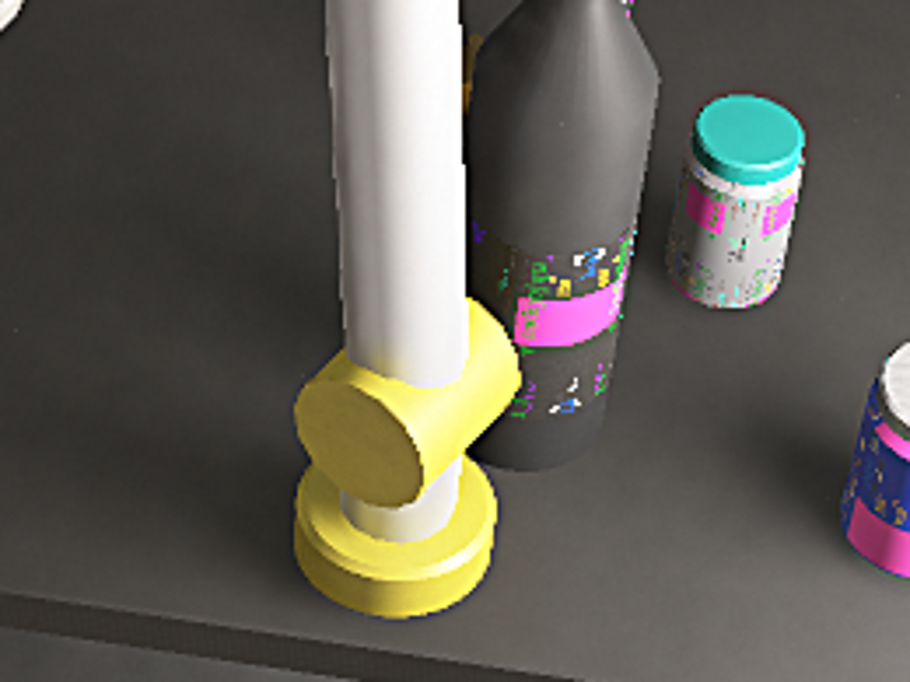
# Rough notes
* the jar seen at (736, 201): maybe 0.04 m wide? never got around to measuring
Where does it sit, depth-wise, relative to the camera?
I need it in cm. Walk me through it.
Actual size ≈ 6.1 cm
Edge pixels: (680, 191), (793, 213)
Apparent size = √((793 - 680)² + (213 - 191)²) = 115 px
Focal length ≈ 3220 px
Depth = focal length × actual size / apparent size = 3220 × 6.1 / 115 = 170.8 cm
